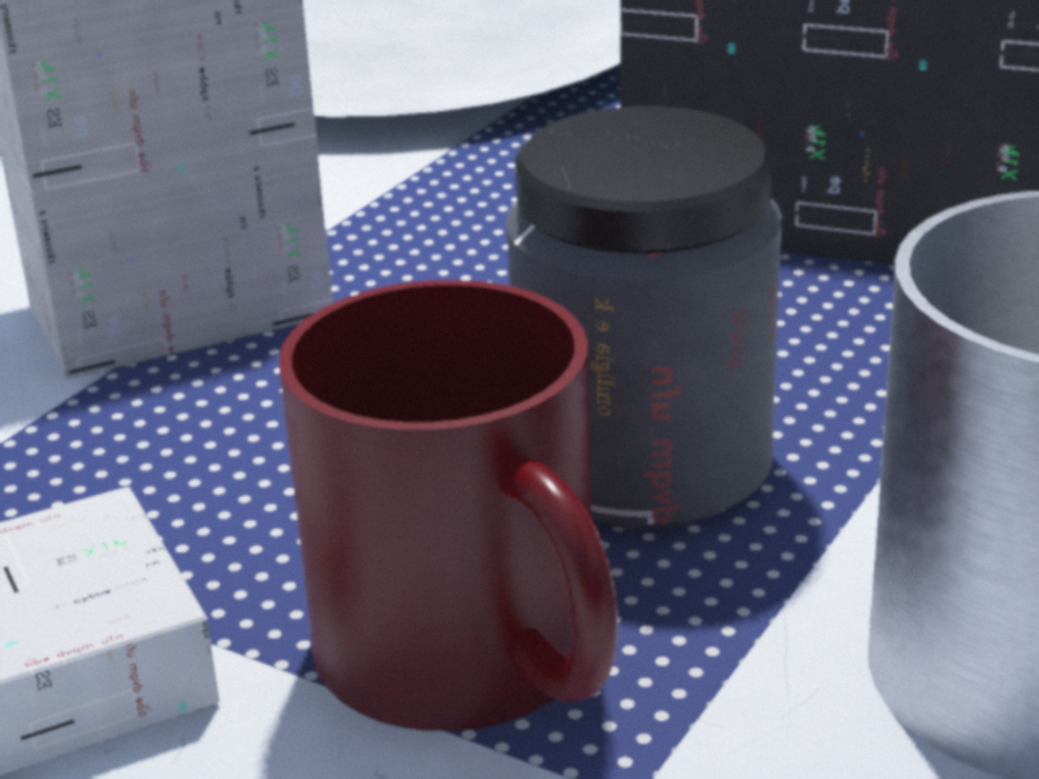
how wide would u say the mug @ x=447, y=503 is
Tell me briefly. Something like 7.1 centimetres.
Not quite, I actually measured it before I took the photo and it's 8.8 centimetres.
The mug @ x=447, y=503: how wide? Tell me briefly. The answer is 8.8 centimetres.
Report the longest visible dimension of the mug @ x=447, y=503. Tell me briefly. 13.9 centimetres end to end.
